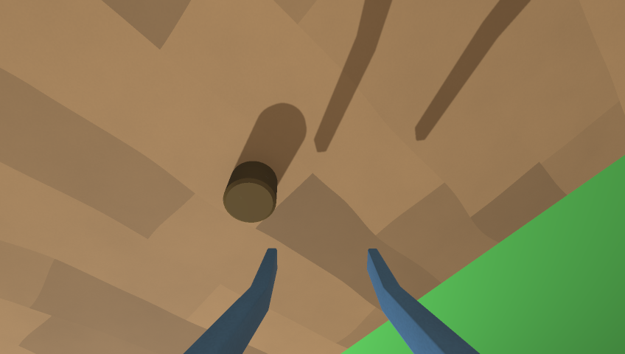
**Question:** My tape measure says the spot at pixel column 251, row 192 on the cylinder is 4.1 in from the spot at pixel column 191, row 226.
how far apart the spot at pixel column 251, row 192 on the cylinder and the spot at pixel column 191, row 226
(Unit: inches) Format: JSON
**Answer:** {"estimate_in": 4.1}

